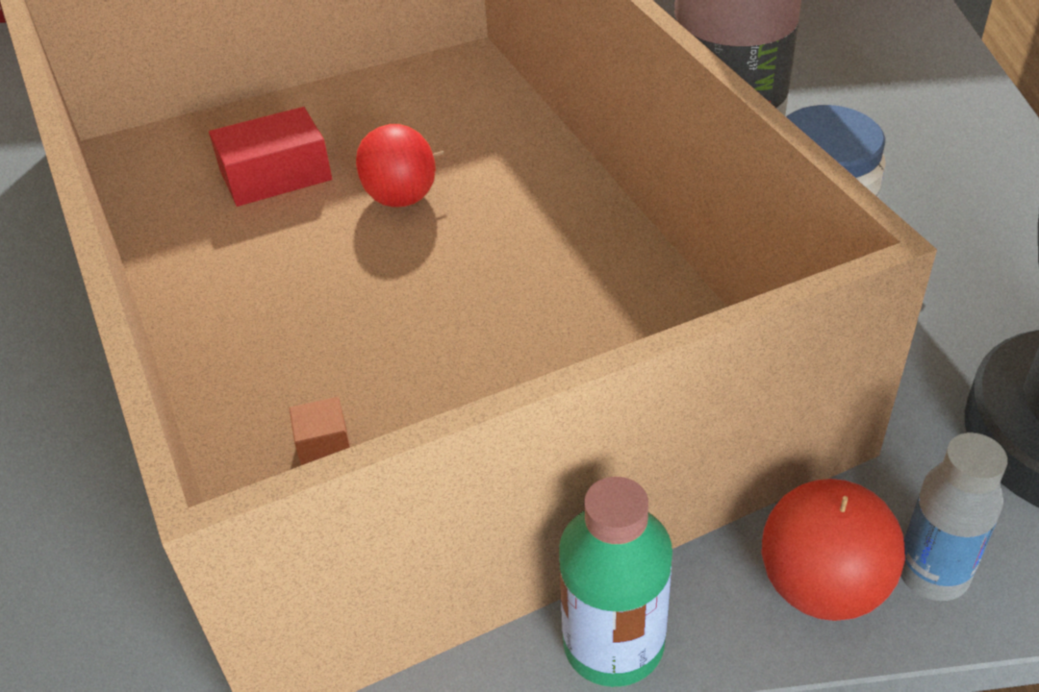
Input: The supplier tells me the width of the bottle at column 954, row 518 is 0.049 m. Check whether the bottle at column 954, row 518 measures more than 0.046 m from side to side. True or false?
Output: true
